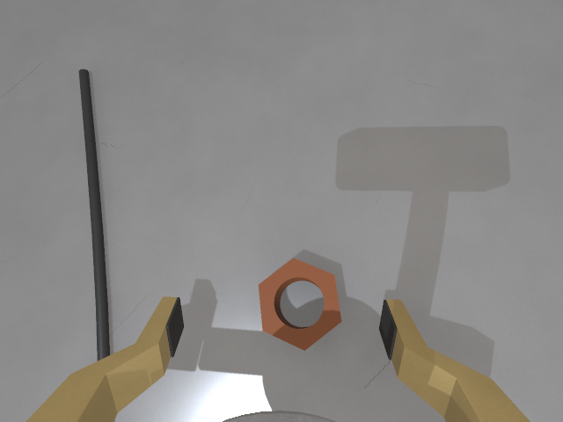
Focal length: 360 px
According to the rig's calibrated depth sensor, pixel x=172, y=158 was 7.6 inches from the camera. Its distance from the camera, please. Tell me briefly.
Pixel x=172, y=158 is at a depth of 7.6 inches.
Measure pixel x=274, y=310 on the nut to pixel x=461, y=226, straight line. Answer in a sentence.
In the real scene, pixel x=274, y=310 on the nut and pixel x=461, y=226 are separated by 3.6 inches, point to point.
